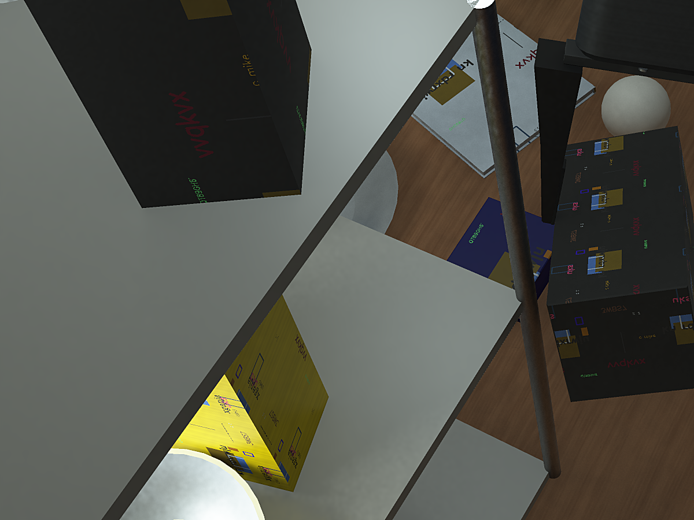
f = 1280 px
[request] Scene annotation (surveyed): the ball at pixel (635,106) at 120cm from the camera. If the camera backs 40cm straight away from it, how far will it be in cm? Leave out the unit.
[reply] 160
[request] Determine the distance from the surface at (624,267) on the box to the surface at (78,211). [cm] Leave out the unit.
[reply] 37.1
